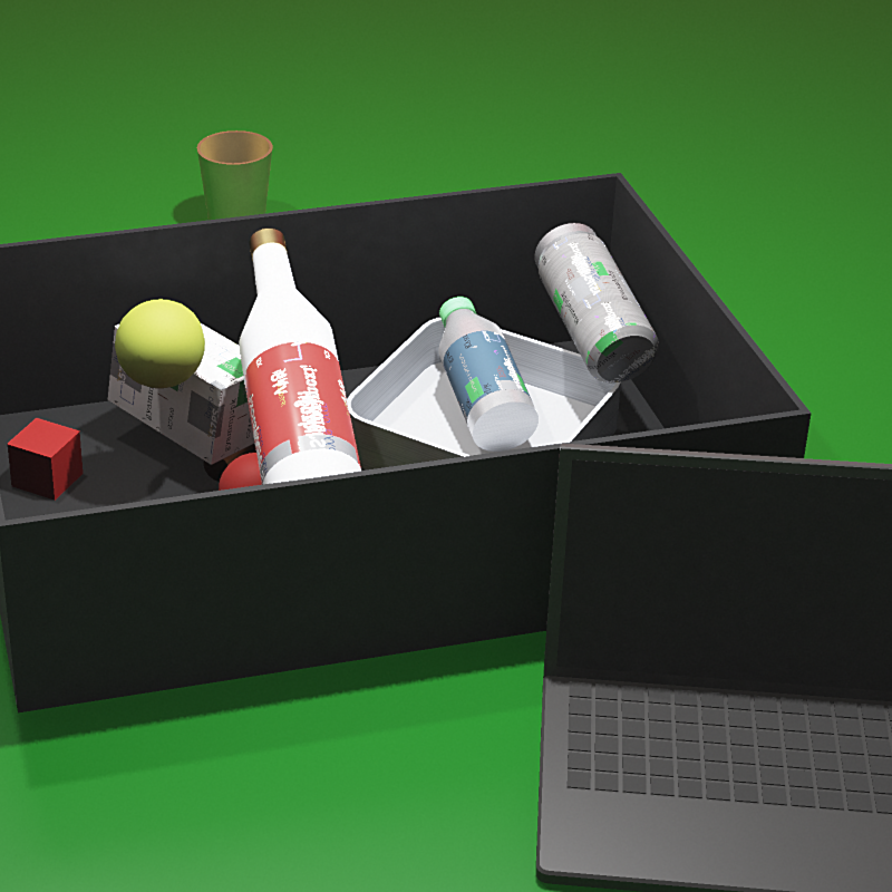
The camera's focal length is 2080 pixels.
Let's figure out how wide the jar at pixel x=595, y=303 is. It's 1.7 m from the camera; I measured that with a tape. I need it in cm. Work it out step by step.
Distance from the camera ≈ 170.0 cm, as given
Opposite edges: (563, 320), (627, 284)
Apparent size = √((627 - 563)² + (320 - 284)²) = 73 px
Physical size = distance from the camera × apparent size / focal length = 170.0 × 73 / 2080 = 6.0 cm
